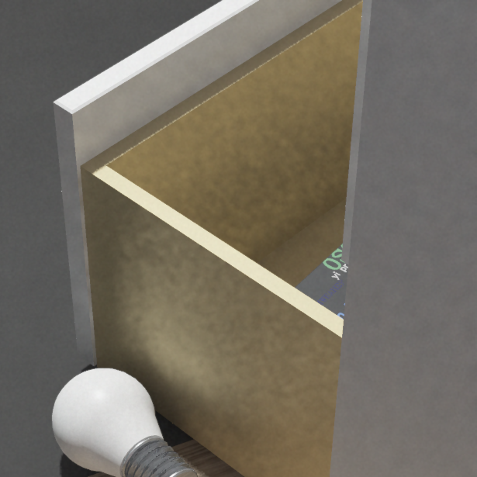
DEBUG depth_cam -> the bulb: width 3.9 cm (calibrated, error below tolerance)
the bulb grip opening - 3.9 cm.
